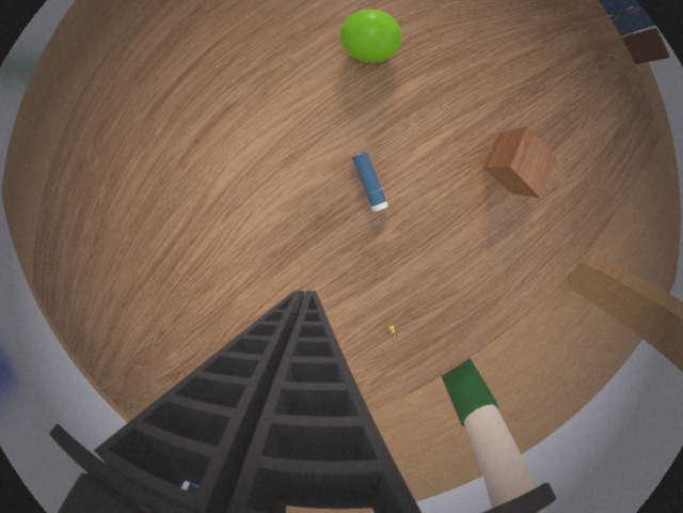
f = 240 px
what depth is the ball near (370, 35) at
16.5 cm
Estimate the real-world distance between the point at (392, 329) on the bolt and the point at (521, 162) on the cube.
26.5 cm
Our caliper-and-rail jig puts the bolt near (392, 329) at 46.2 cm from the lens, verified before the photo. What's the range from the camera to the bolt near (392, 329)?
46.2 cm
